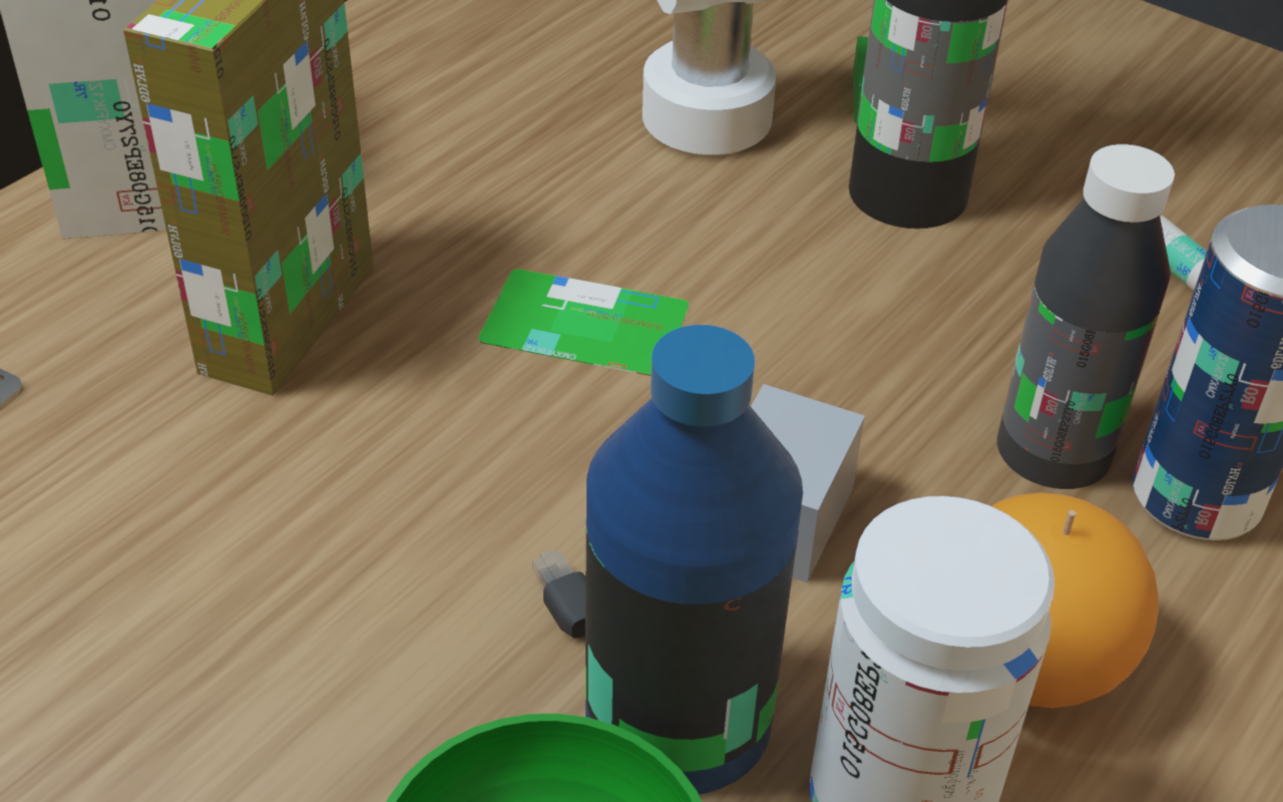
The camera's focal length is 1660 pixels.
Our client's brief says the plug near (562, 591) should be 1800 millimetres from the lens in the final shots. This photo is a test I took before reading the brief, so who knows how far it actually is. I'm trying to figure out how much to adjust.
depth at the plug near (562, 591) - 625 millimetres
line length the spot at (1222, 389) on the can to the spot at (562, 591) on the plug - 256 millimetres
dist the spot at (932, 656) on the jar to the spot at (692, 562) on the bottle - 75 millimetres
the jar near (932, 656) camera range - 477 millimetres
